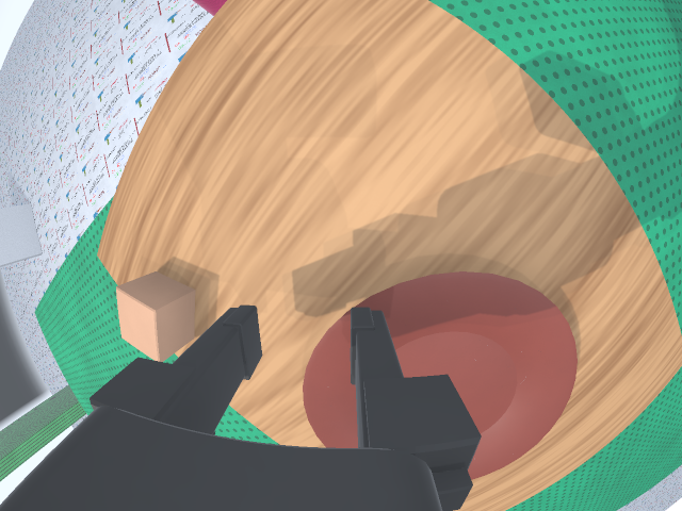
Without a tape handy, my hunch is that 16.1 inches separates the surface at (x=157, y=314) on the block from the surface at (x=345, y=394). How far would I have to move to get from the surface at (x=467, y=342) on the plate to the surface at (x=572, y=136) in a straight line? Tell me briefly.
Around 4.8 inches, point to point.
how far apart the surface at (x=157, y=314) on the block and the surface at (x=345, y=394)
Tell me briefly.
Just about 4.5 inches.
